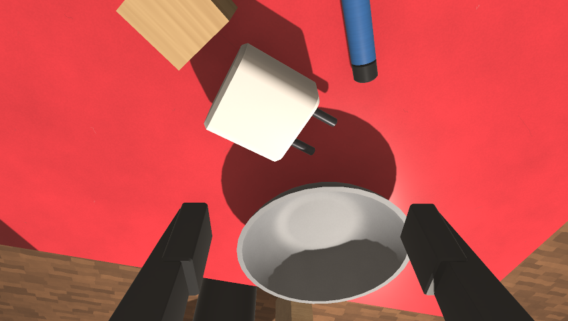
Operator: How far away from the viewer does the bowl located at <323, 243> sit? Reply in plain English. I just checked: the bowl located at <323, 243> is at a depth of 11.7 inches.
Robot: The distance between the lens and the bowl located at <323, 243> is 11.7 inches.
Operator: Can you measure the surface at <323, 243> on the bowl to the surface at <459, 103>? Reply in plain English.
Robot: The Euclidean distance from the surface at <323, 243> on the bowl to the surface at <459, 103> measures 6.4 inches.
